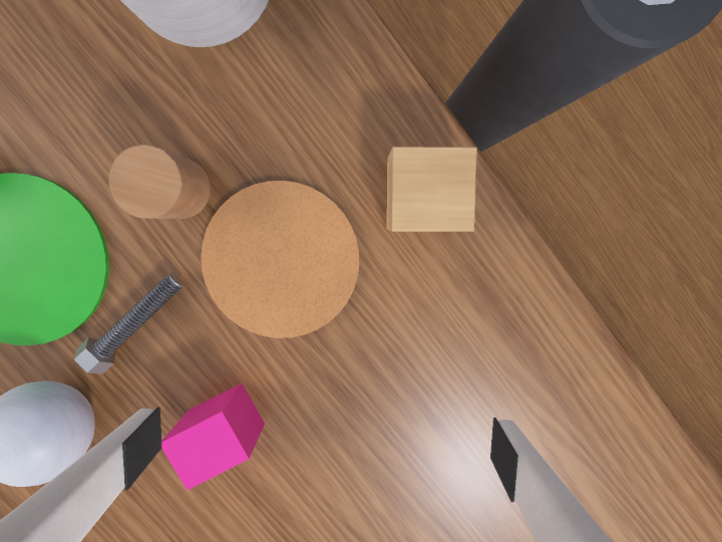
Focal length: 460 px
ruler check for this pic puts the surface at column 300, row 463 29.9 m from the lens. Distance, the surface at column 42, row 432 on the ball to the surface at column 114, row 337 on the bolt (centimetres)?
5.9 centimetres

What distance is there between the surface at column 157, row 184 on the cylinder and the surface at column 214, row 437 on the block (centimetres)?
13.6 centimetres

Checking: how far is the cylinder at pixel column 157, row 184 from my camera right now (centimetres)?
23.3 centimetres

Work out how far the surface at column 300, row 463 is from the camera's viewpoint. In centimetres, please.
Roughly 29.9 centimetres. The 29.9 m figure must have the wrong number or unit.

